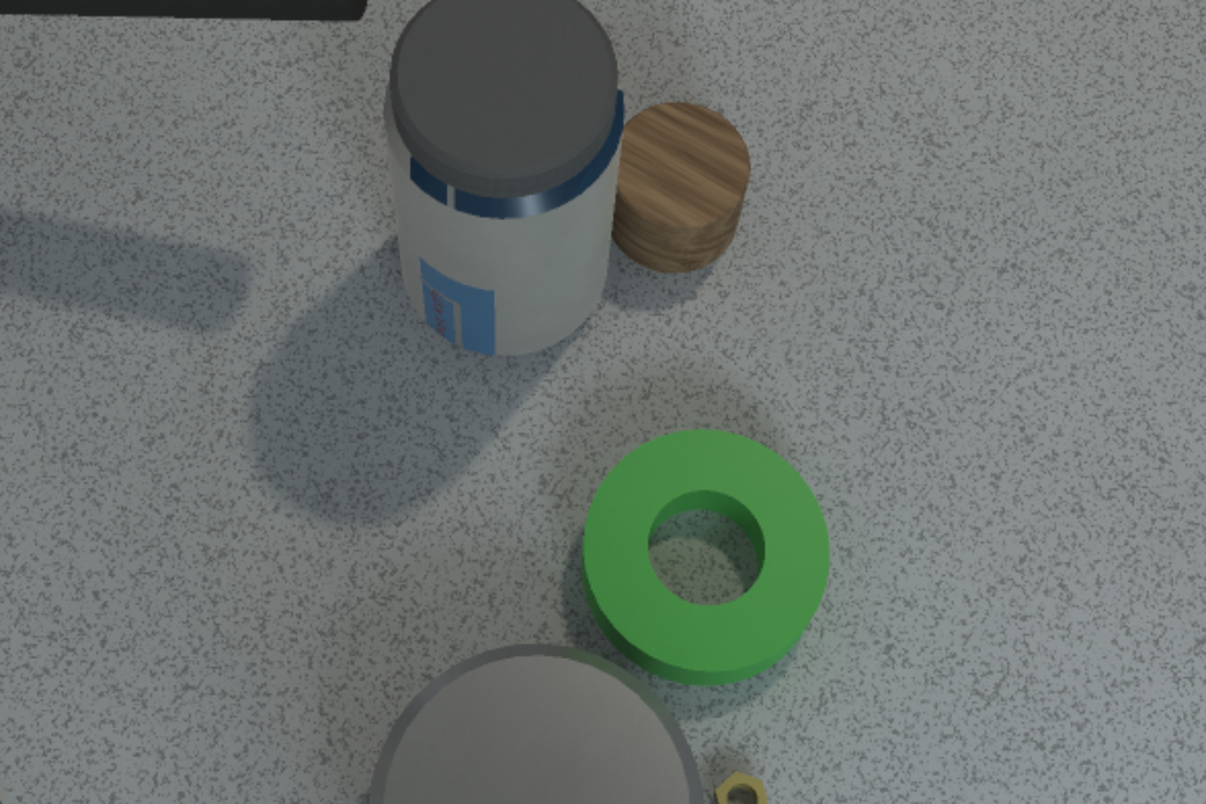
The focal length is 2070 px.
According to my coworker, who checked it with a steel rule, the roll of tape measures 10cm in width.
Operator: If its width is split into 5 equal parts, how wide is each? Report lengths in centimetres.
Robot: 2cm
